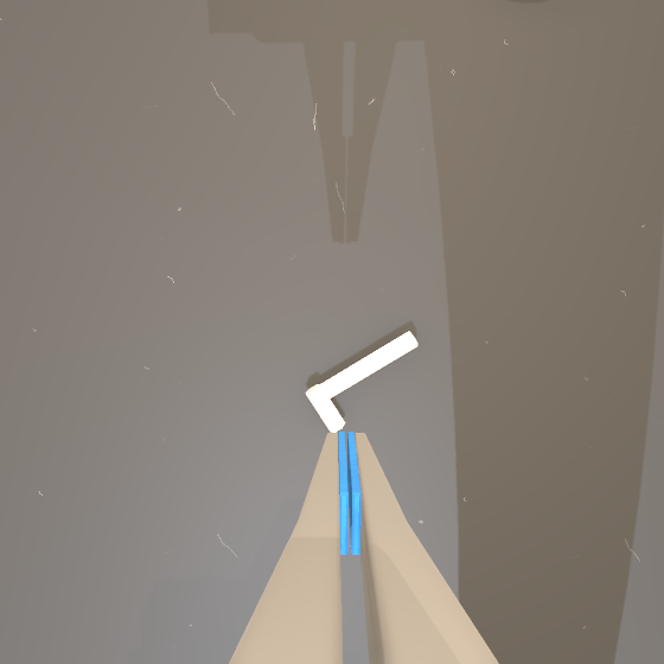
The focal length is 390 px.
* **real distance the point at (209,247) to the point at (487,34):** 166 millimetres
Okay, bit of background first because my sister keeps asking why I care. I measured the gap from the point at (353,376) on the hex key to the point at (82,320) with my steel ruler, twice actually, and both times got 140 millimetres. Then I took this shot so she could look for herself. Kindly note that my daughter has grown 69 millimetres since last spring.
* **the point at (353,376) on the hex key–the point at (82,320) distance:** 140 millimetres
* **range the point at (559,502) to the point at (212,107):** 275 millimetres
